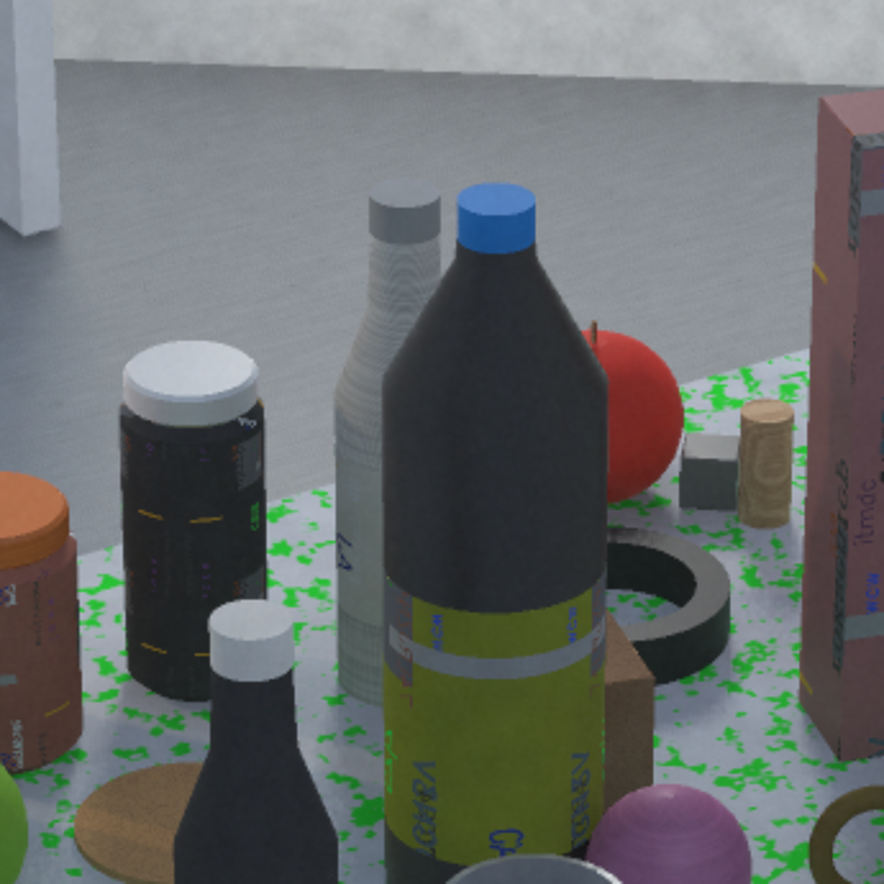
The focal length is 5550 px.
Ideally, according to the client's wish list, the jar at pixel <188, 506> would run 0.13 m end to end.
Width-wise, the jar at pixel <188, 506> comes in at 0.06 m.
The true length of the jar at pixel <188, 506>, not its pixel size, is 0.15 m.
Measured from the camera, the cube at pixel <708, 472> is 2.55 m away.
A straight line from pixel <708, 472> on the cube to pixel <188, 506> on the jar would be 0.3 m long.
